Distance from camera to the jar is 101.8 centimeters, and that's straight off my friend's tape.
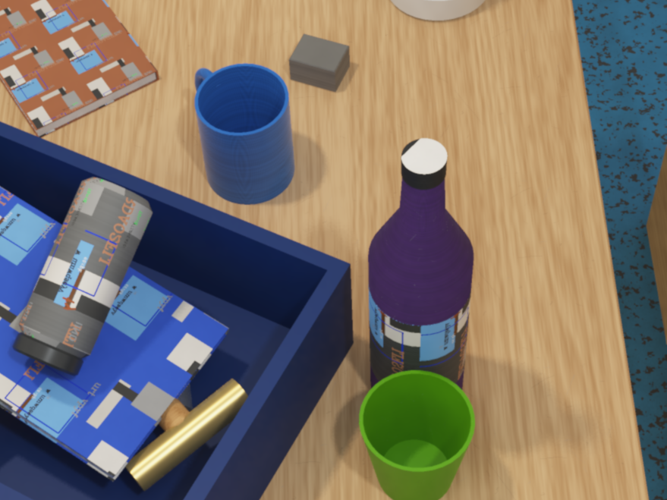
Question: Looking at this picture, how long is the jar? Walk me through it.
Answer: Distance = 101.8 cm (your figure)
Endpoints: (44, 362), (121, 187)
Span in the image = √((121 - 44)² + (362 - 187)²) = 191 px
Focal length ≈ 1440 px
True span = distance × span in the image / focal length = 101.8 × 191 / 1440 = 13.5 cm
